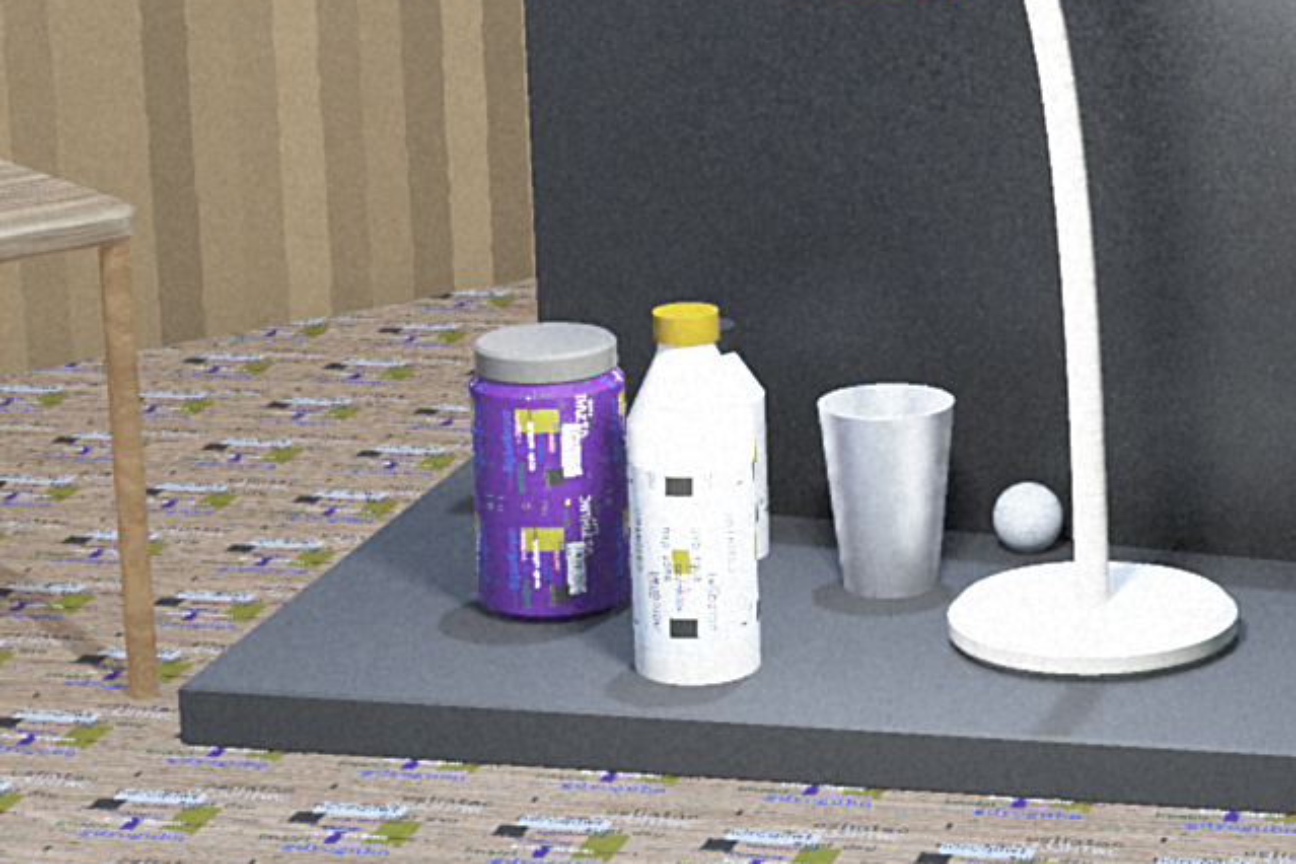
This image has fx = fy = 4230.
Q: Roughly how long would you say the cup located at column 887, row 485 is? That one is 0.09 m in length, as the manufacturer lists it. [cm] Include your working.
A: True size ≈ 9.0 cm (as stated)
No estimate is needed, so the answer is 9.0 cm.
